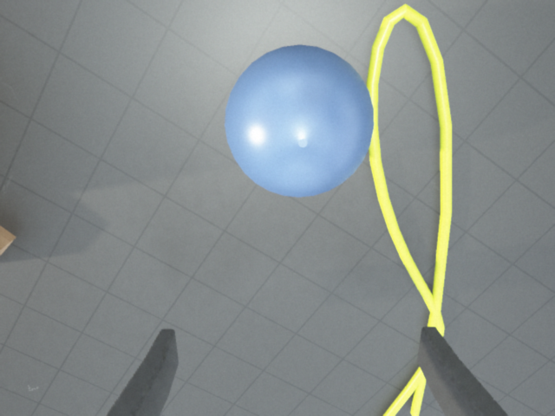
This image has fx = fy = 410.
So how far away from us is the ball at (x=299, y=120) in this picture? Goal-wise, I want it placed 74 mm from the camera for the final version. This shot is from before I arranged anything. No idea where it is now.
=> Maybe 100 mm.
